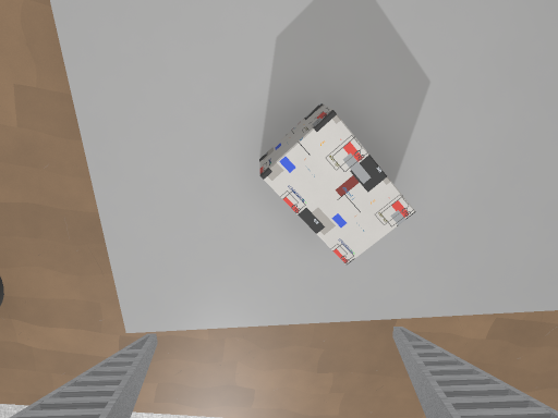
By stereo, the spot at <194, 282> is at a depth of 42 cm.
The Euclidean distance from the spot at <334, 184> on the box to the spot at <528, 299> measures 34.2 cm.
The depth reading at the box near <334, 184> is 31.4 cm.
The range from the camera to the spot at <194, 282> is 42 cm.
